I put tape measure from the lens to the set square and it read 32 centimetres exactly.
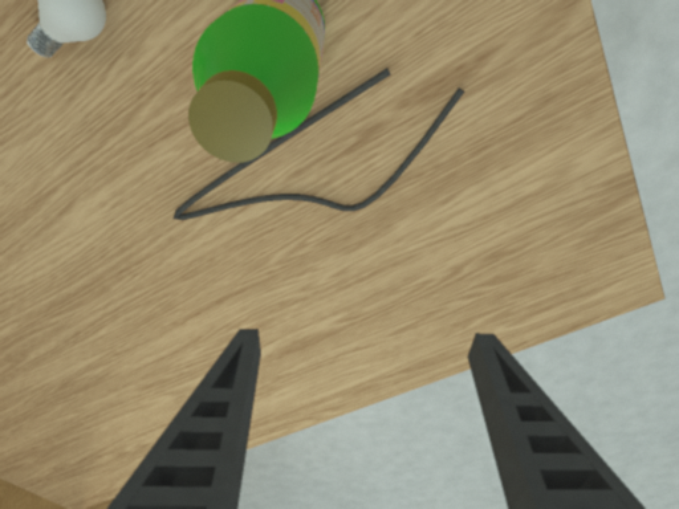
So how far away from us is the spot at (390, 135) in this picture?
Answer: 35 centimetres
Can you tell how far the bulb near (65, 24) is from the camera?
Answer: 27 centimetres
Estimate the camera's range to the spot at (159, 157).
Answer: 36 centimetres
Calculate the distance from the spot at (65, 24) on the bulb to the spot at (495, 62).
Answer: 29 centimetres
